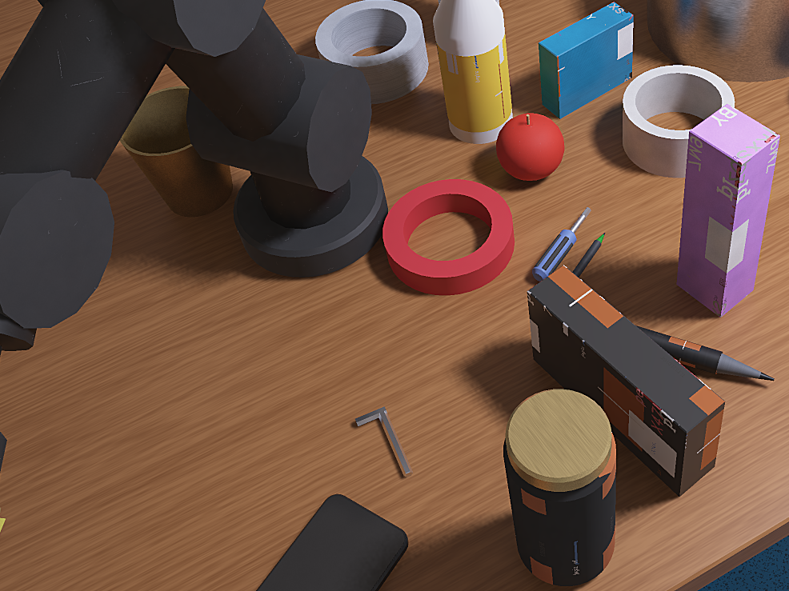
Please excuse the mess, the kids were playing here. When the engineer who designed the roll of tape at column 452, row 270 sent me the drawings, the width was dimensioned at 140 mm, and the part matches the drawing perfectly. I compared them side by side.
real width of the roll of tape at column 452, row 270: 140 mm
